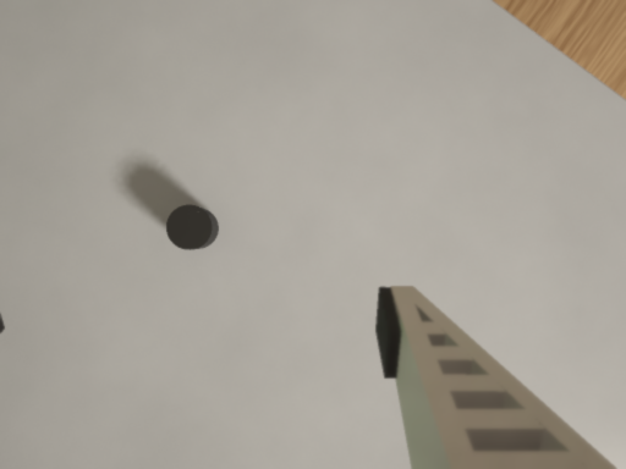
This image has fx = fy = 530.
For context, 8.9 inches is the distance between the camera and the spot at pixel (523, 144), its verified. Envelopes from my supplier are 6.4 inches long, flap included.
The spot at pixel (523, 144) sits 8.9 inches from the camera.
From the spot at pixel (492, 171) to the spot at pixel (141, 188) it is 5.8 inches.
